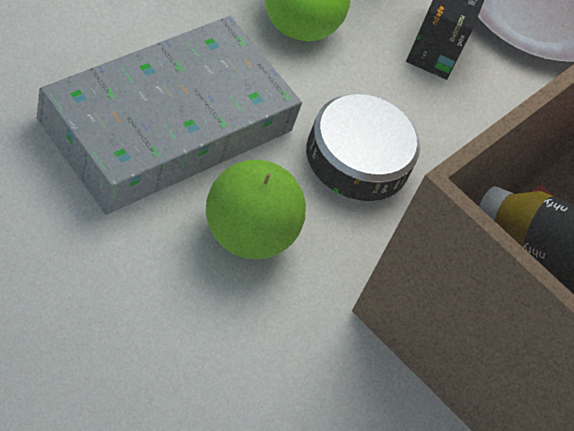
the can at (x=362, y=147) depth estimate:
0.929 m
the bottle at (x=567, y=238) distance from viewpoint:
0.758 m
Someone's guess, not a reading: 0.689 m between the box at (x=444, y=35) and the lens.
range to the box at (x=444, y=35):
1.002 m
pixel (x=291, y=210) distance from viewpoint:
0.852 m
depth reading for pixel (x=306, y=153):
0.953 m
